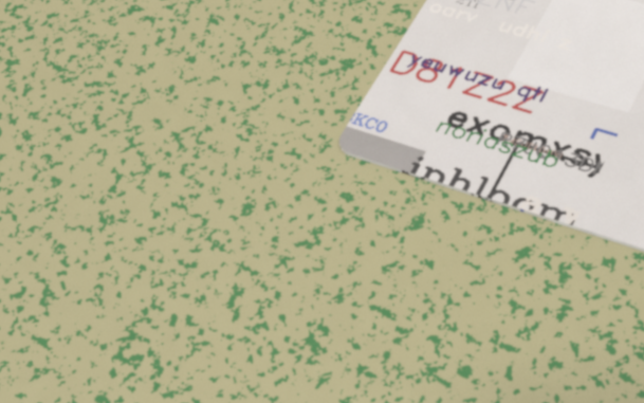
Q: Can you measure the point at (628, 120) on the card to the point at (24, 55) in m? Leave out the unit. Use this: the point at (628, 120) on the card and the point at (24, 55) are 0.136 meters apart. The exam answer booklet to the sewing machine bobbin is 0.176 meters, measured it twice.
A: 0.136
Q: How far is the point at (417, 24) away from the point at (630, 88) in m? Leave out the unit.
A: 0.05
